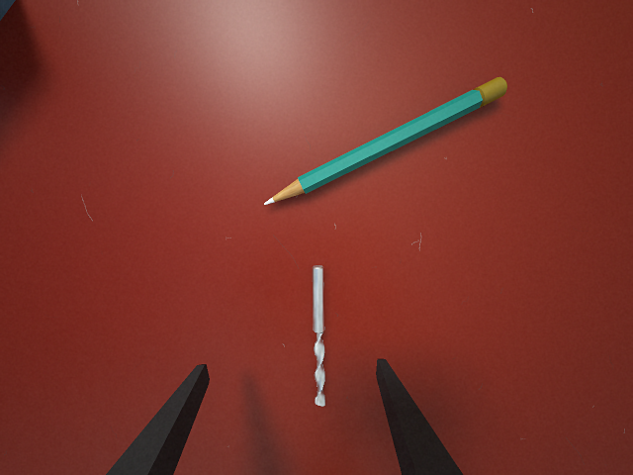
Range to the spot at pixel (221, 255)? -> 13.2 centimeters
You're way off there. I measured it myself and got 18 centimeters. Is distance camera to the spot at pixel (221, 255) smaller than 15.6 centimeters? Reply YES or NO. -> NO
